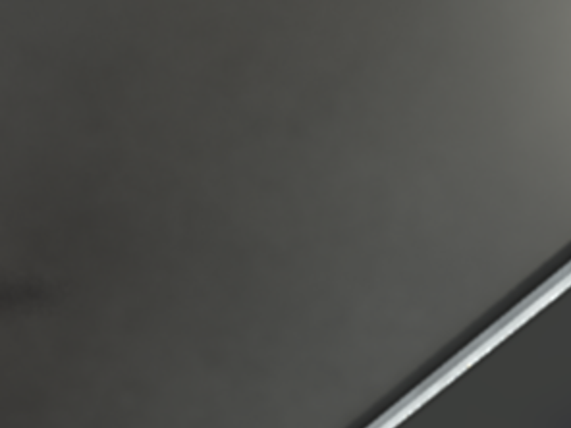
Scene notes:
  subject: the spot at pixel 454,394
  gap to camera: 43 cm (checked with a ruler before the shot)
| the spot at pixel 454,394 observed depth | 43 cm |
